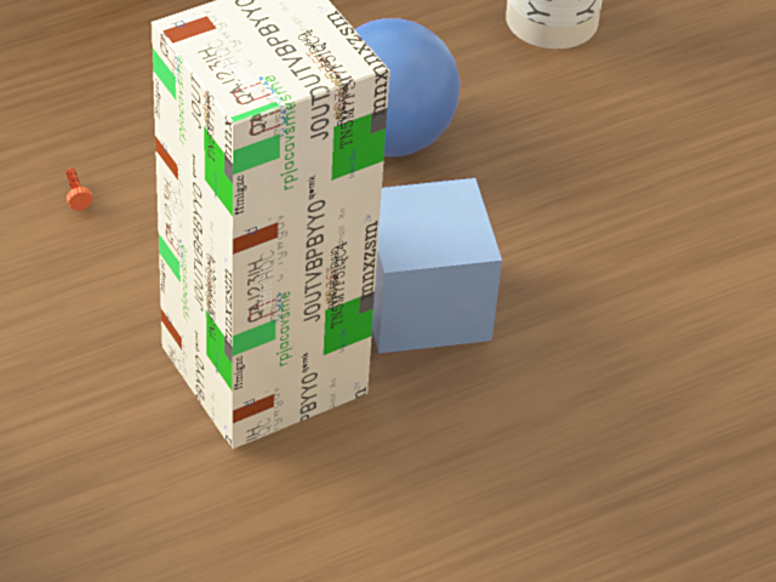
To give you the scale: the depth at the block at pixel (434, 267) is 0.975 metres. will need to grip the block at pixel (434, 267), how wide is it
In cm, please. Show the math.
Distance from the camera ~ 97.5 cm (your figure)
Edge pixels: (376, 270), (500, 258)
Size in pixels = sqrt((500 - 376)**2 + (270 - 258)**2) = 125 px
Focal length ~ 2230 px
Real size = distance from the camera * size in pixels / focal length = 97.5 * 125 / 2230 = 5.5 cm
